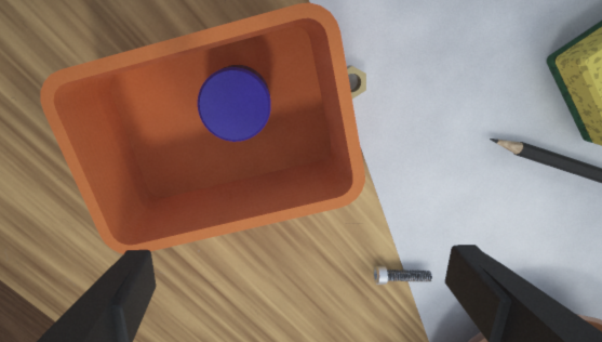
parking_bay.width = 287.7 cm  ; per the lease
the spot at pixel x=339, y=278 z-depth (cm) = 26
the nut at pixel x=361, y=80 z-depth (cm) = 20.8
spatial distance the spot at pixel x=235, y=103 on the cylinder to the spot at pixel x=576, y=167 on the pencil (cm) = 21
